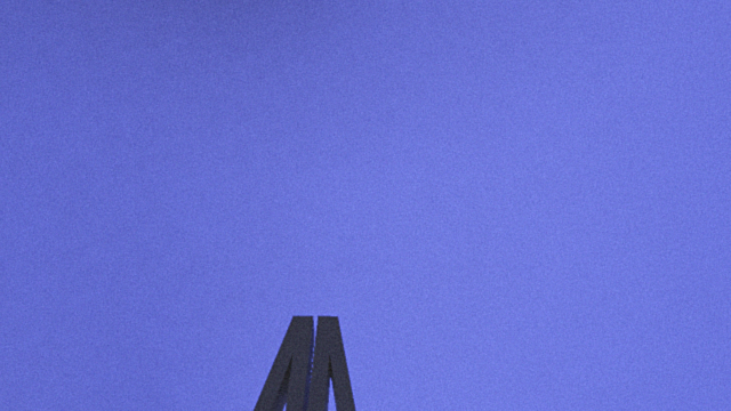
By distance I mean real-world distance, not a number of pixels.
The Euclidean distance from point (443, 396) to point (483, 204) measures 10.7 centimetres.
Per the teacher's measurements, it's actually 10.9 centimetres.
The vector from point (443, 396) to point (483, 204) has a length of 10.9 centimetres.
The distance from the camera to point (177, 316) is 27.4 centimetres.
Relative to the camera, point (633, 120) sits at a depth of 21.3 centimetres.
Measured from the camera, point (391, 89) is 20.8 centimetres away.
